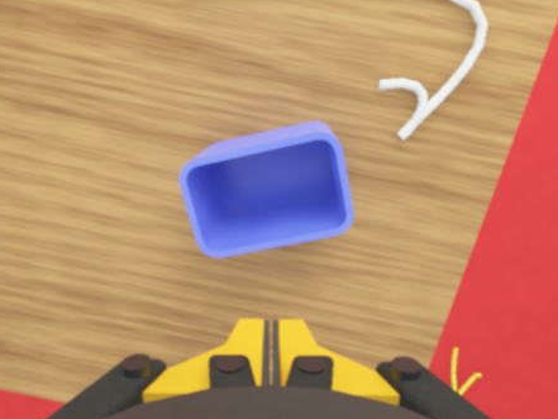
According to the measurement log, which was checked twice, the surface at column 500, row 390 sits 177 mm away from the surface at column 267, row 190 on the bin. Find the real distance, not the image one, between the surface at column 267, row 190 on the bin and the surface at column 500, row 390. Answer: 177 mm
